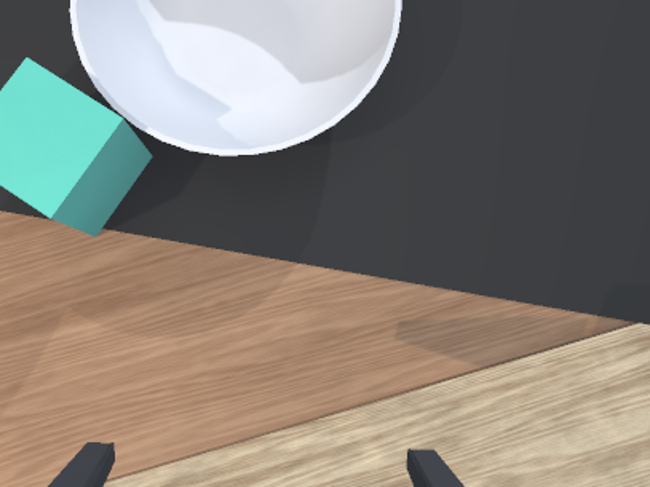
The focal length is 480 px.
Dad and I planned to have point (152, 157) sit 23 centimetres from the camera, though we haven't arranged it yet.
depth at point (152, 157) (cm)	26
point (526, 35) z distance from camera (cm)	29
